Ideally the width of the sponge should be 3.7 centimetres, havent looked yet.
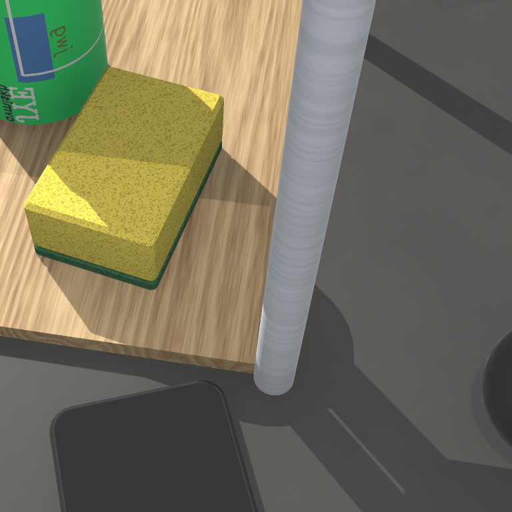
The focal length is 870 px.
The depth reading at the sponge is 36.4 centimetres.
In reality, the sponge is 6.5 centimetres wide.
